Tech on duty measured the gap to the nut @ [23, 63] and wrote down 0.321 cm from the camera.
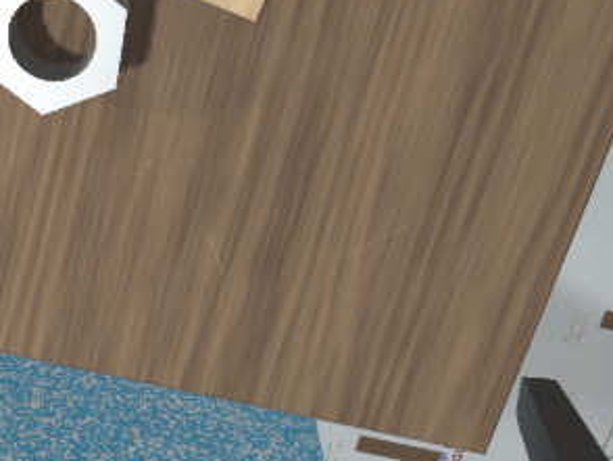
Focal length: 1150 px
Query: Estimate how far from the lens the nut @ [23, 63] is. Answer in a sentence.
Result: That 0.321 cm doesn't fit this picture. I'd estimate 0.321 m.
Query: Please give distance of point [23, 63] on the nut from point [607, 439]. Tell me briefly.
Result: Somewhere around 1.25 m.
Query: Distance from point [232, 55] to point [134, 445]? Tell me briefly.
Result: Roughly 0.326 m in a straight line.
